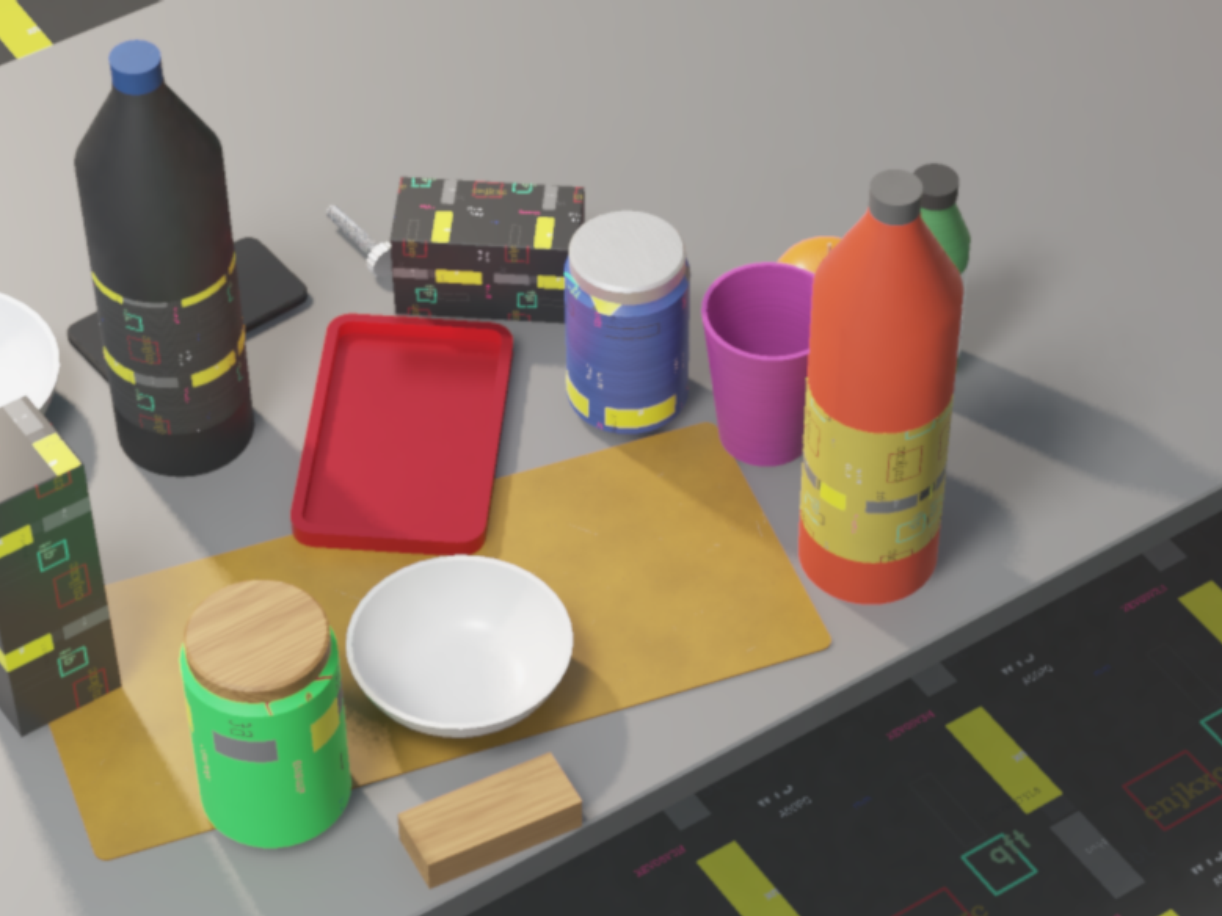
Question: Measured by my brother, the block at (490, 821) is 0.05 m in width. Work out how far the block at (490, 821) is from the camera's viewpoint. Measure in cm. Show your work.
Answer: True size ≈ 5.0 cm (from the question)
Edges: (475, 783), (505, 857)
Size in the image = sqrt((505 - 475)^2 + (857 - 783)^2) = 80 px
Focal length ≈ 3540 px
Depth = focal length * true size / size in the image = 3540 * 5.0 / 80 = 221.2 cm
